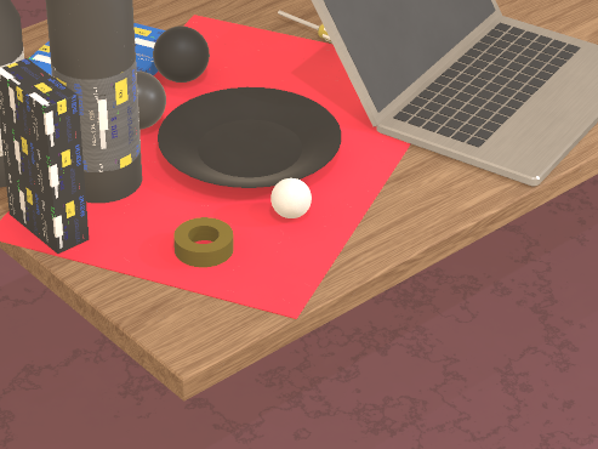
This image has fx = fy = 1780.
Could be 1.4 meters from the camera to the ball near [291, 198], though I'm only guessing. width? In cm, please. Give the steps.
Depth ≈ 186.4 cm
Edge pixels: (271, 198), (311, 198)
Span in pixels = 311 - 271 = 40 px
Actual span = depth * span in pixels / focal length = 186.4 * 40 / 1780 = 4.2 cm
